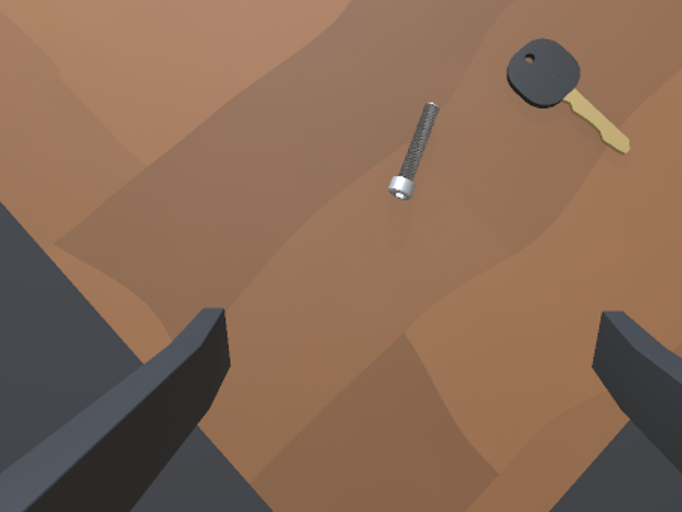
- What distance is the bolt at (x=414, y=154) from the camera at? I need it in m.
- about 0.186 meters
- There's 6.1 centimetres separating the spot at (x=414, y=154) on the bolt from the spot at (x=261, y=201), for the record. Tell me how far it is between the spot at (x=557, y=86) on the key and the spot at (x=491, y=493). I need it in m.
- about 0.153 meters
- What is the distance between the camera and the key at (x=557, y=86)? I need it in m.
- about 0.191 meters
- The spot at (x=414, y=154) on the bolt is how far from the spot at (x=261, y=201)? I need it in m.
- 0.061 meters
